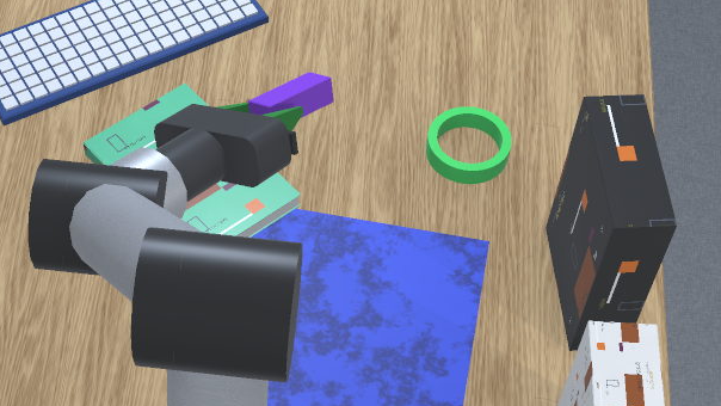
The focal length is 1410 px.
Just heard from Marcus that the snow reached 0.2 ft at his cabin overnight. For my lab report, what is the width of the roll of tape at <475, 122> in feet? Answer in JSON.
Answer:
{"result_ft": 0.3}
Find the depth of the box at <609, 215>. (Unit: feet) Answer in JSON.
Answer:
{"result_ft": 4.4}
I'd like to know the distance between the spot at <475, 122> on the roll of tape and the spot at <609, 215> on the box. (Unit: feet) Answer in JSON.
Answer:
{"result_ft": 1.2}
